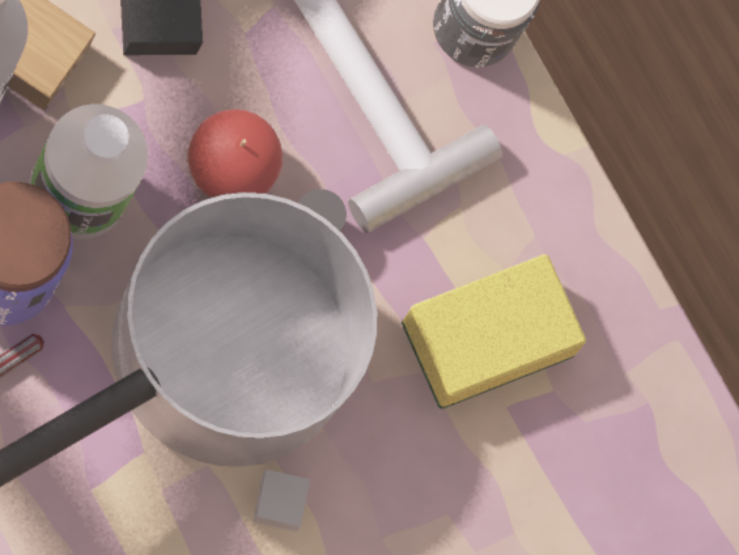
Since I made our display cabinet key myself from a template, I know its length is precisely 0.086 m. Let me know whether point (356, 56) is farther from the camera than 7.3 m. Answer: no
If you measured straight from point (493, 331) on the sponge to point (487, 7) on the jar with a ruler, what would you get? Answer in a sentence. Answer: Measured point to point, point (493, 331) on the sponge and point (487, 7) on the jar are 0.2 m apart.
